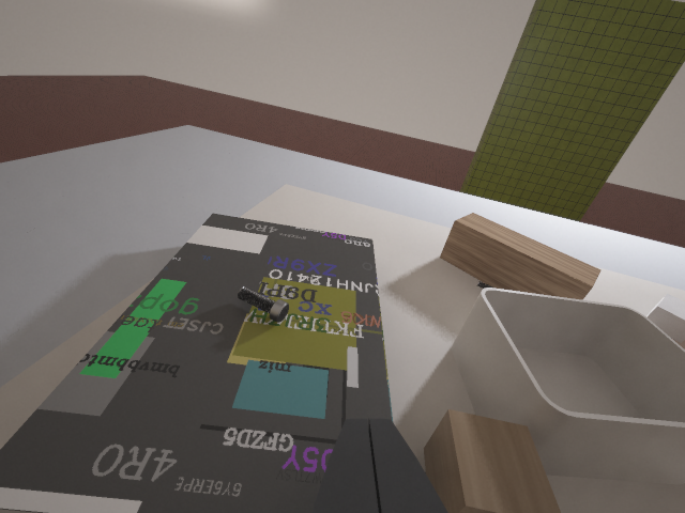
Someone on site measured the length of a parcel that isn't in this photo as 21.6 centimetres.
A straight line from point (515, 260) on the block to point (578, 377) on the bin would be 10.3 centimetres long.
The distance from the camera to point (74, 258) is 23.8 centimetres.
